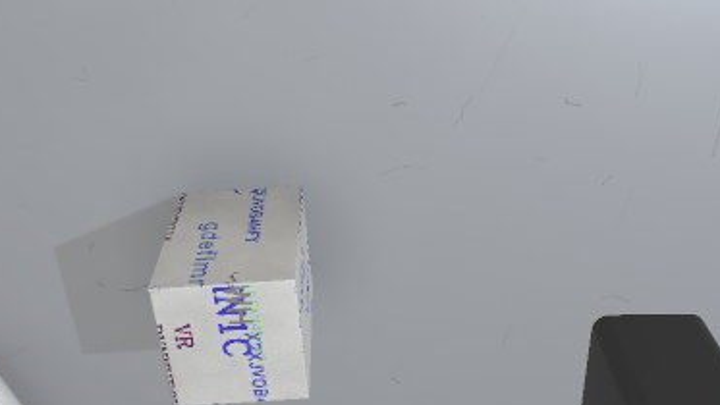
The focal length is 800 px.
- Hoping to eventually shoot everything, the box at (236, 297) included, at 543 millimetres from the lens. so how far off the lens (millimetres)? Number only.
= 314
